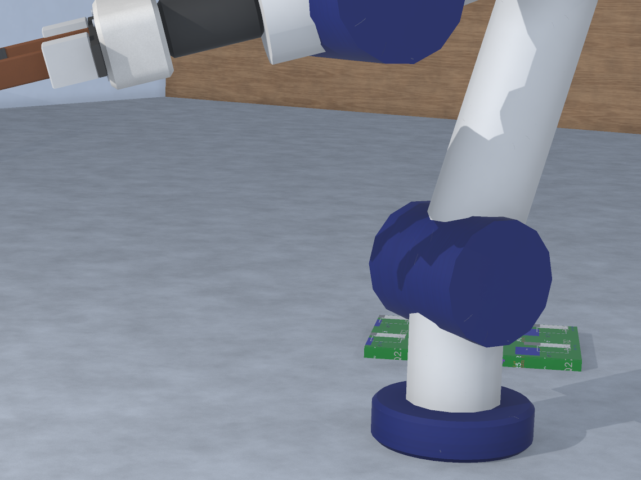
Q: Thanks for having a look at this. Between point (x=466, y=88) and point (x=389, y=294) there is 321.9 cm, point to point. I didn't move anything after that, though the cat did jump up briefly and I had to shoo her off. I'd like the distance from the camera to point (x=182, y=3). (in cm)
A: approximately 94.6 cm
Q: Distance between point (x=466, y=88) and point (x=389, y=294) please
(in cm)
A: 321.9 cm
